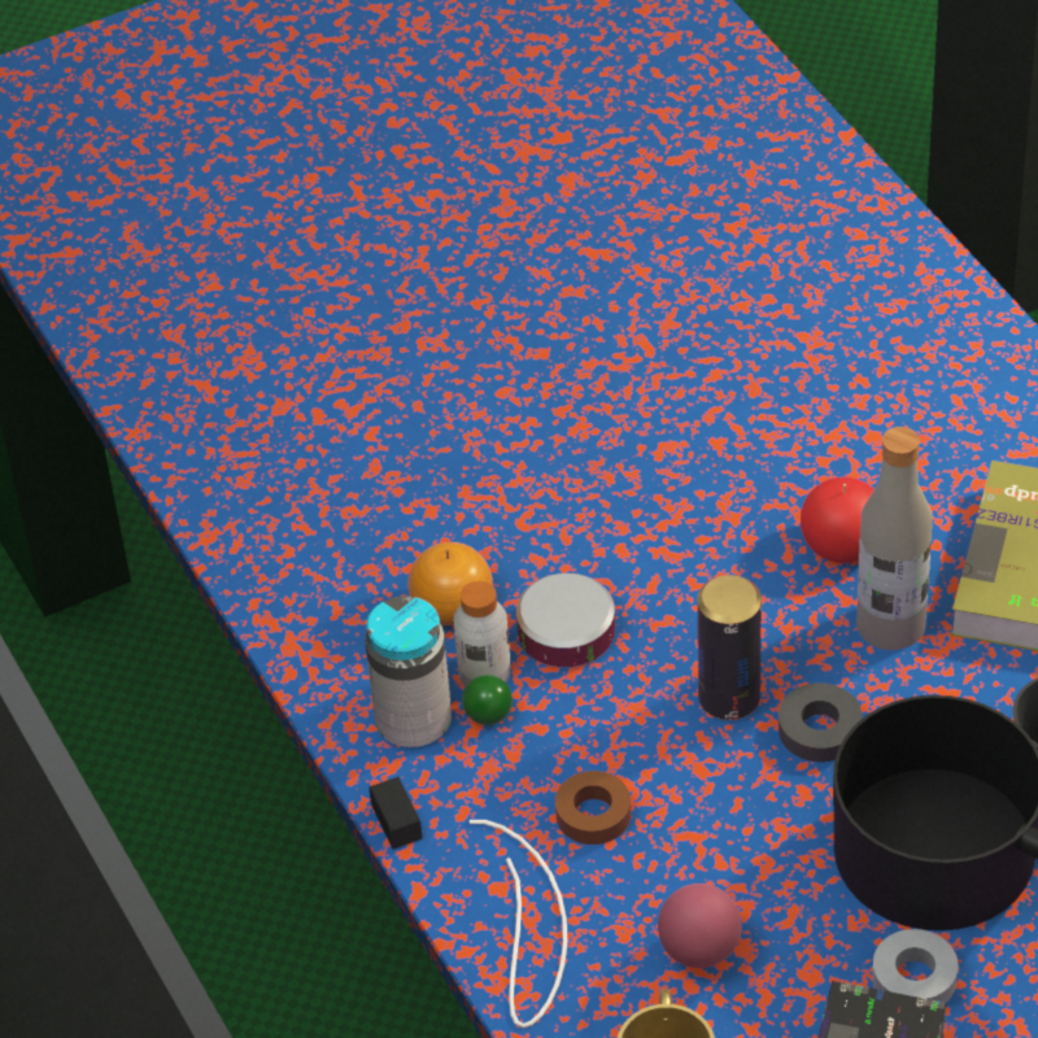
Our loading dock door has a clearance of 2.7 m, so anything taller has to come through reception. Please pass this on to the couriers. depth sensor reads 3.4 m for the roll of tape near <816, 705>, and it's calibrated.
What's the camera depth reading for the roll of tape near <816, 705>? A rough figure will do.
That's given as 3.4 m.
